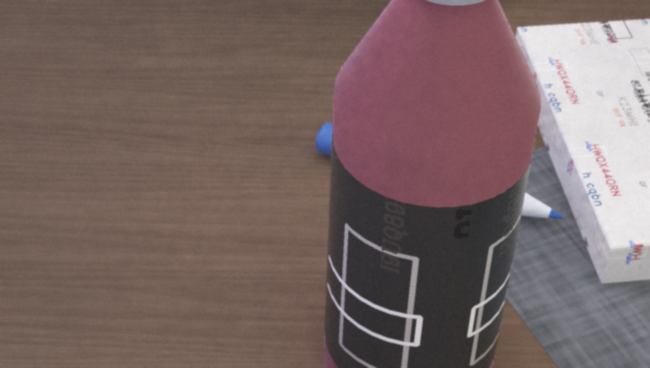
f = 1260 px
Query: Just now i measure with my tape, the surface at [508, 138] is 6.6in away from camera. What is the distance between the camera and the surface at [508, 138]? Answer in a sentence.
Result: It's 6.6in away.
